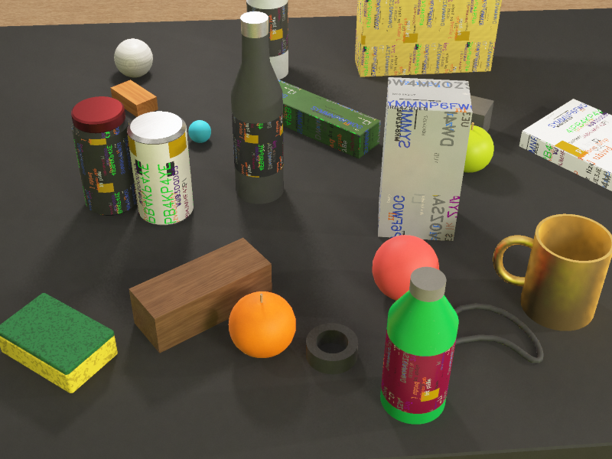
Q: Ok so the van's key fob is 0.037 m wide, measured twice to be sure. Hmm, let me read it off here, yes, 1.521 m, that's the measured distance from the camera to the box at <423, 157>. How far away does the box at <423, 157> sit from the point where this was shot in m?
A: 1.521 m.
